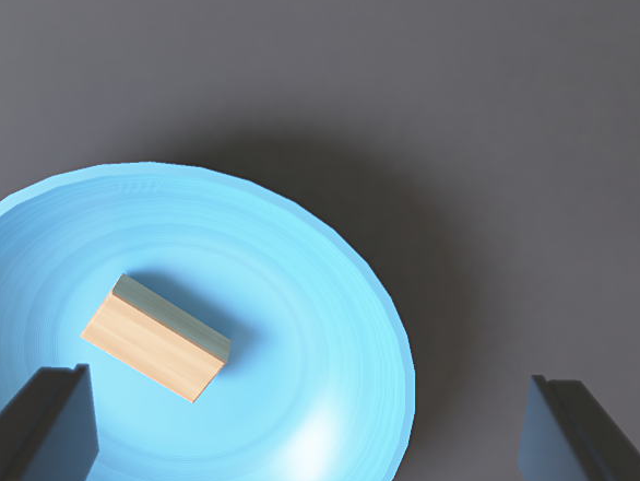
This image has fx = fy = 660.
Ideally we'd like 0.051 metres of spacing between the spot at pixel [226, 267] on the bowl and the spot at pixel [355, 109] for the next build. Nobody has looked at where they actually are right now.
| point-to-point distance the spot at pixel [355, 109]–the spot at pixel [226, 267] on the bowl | 0.064 metres. |
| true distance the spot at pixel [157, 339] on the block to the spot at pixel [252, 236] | 0.044 metres. |
